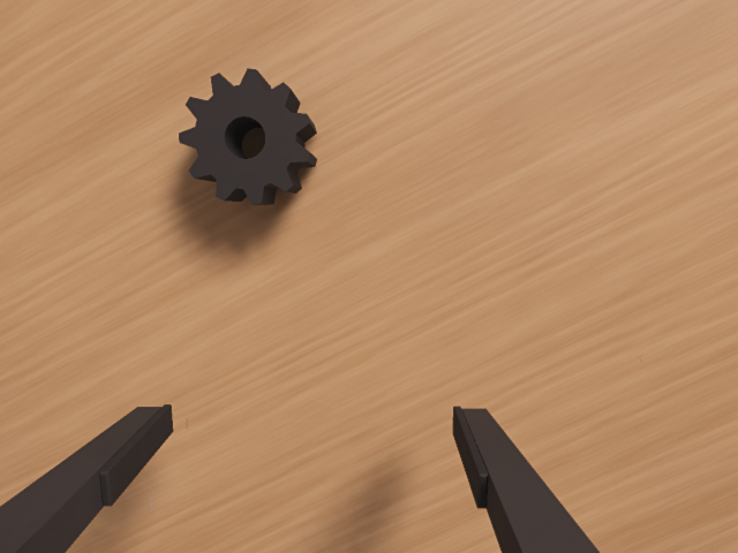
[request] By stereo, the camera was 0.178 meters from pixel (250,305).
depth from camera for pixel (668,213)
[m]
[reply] 0.172 meters
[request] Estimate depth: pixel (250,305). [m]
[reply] 0.178 meters
